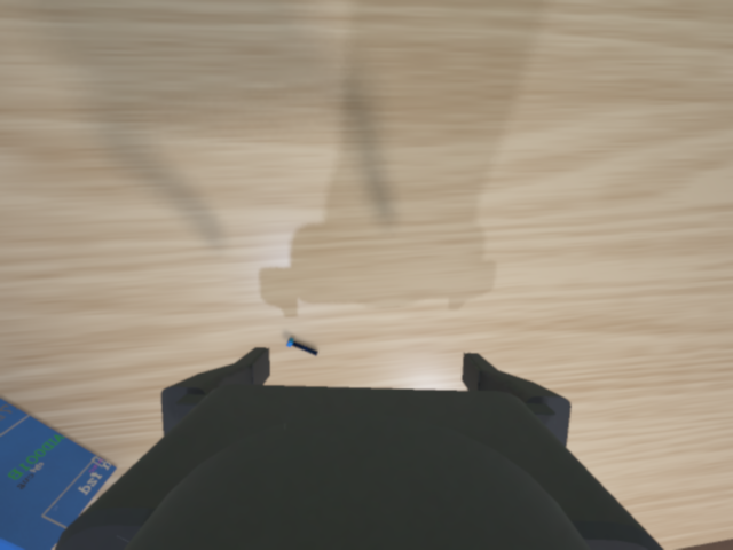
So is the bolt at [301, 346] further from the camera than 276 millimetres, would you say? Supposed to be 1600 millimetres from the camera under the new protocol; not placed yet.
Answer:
Nope.
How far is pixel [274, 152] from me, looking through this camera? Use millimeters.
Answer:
162
